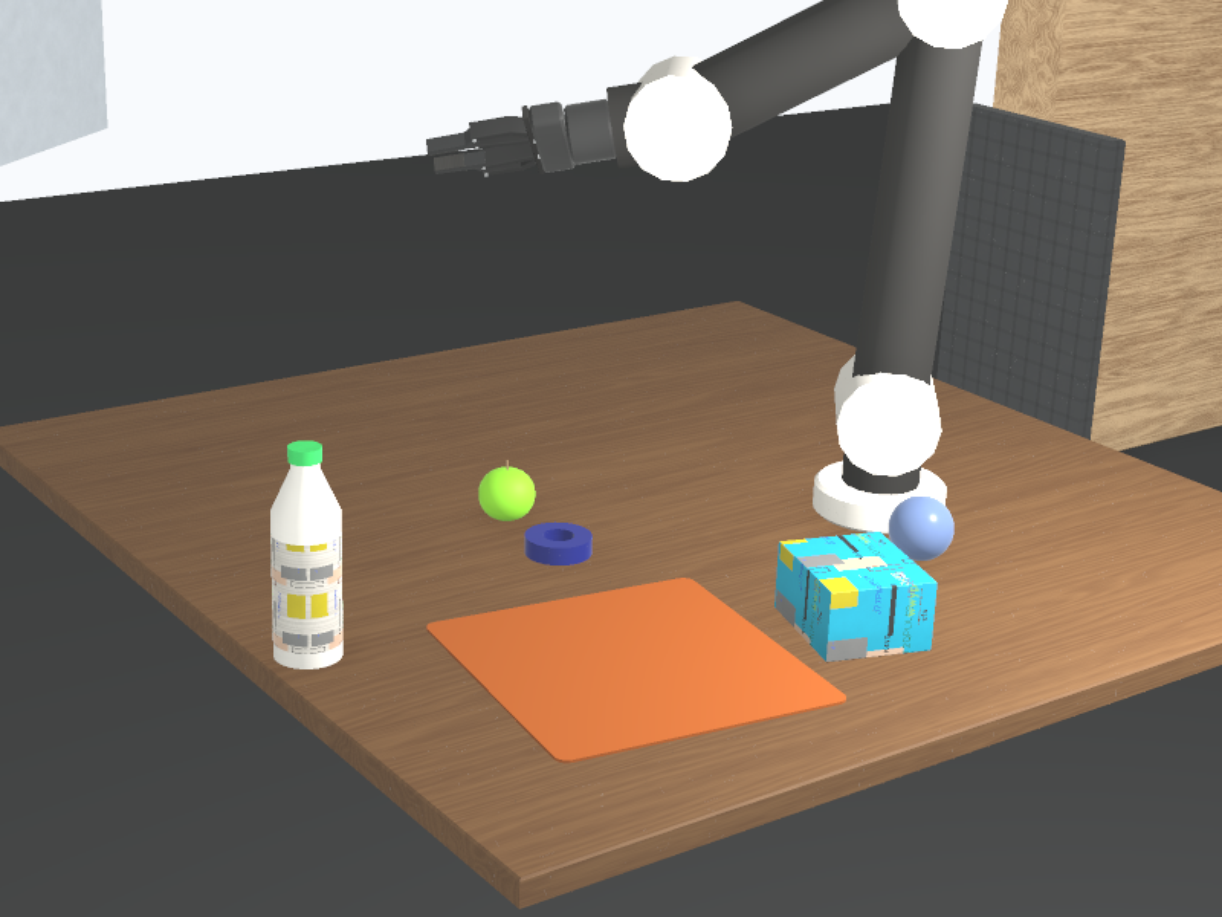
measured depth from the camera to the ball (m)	2.1
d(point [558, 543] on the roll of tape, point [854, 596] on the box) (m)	0.3
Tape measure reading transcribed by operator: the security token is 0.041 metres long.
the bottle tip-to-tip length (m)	0.2
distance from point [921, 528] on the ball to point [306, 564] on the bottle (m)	0.6
